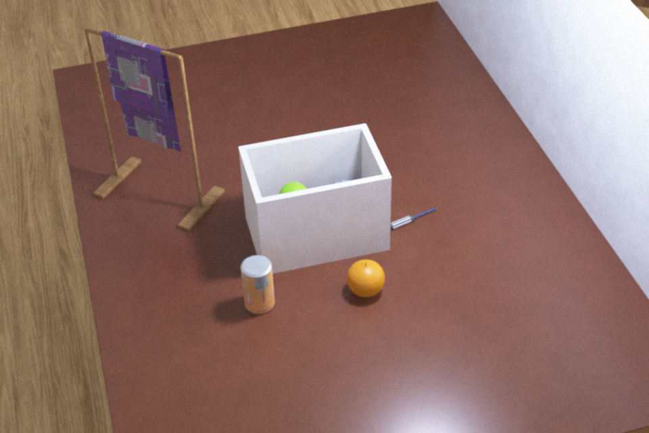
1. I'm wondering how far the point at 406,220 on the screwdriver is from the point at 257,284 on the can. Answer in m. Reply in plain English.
They're about 0.44 m apart.
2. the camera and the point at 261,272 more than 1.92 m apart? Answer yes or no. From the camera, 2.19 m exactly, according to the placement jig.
Yes.
